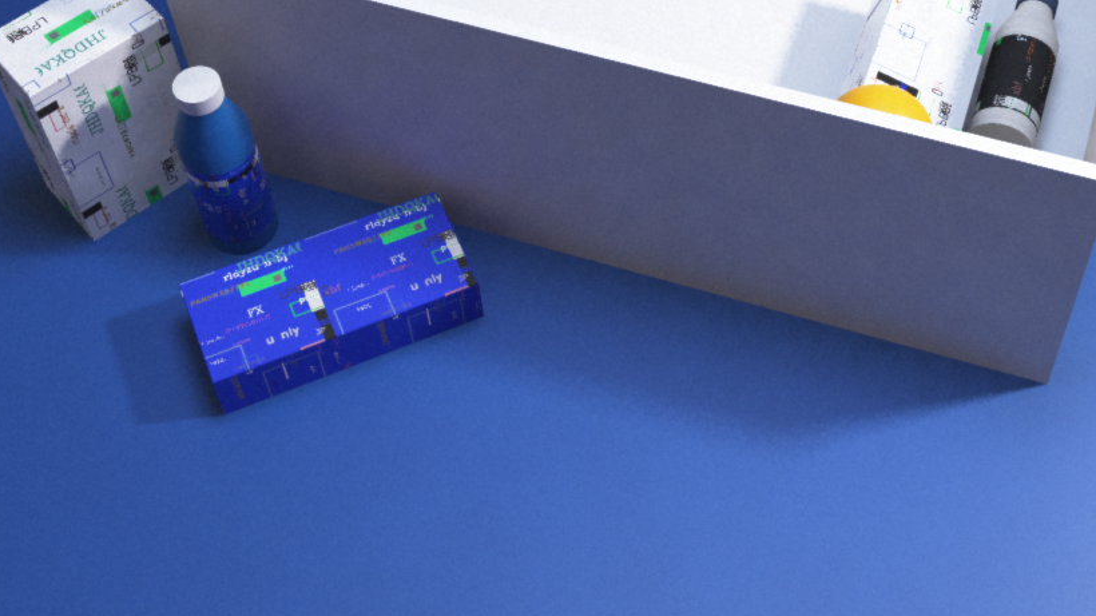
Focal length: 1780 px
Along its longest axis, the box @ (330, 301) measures 17.8 cm.
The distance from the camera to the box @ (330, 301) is 115.7 cm.
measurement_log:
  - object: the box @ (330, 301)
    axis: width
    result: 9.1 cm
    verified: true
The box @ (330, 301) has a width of 9.1 cm.
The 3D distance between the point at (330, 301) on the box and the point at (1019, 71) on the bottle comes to 50.5 cm.
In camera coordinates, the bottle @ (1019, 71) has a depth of 126.2 cm.
